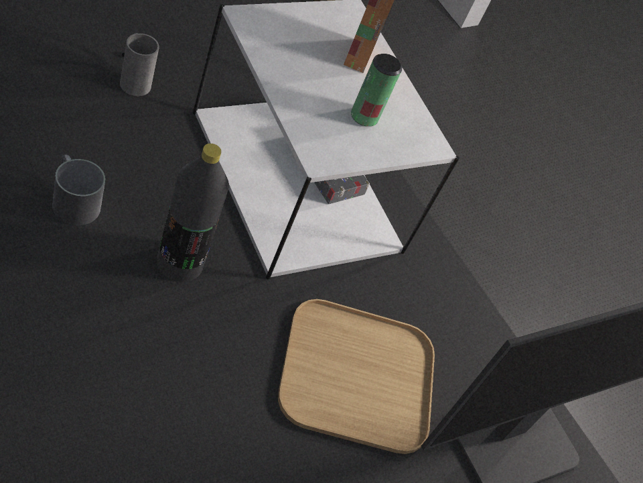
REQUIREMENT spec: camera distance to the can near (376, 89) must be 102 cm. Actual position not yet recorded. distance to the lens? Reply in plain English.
The can near (376, 89) sits 164 cm from the camera.
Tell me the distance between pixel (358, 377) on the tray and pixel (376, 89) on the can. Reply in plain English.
Between pixel (358, 377) on the tray and pixel (376, 89) on the can, the distance is 52 cm.
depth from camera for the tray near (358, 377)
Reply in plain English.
The range from the camera to the tray near (358, 377) is 173 cm.
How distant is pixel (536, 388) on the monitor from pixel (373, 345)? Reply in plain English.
The direct distance between pixel (536, 388) on the monitor and pixel (373, 345) works out to 37 cm.
